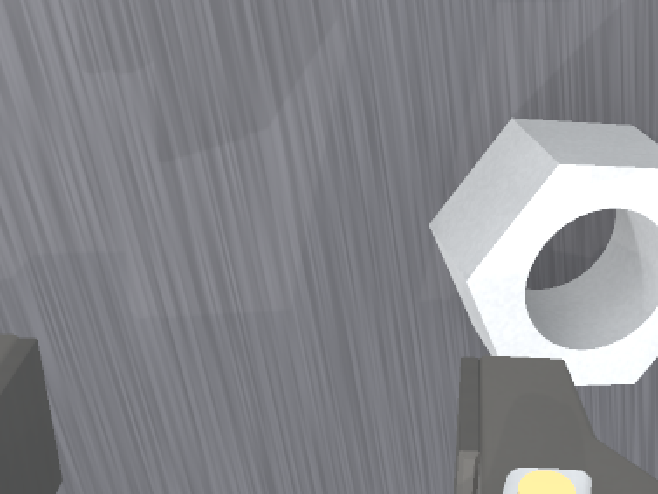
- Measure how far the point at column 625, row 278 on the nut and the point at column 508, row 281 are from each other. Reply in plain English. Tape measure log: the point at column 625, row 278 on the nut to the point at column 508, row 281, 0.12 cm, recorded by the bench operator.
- Roughly 2.4 cm. The 0.12 cm figure must have the wrong number or unit.
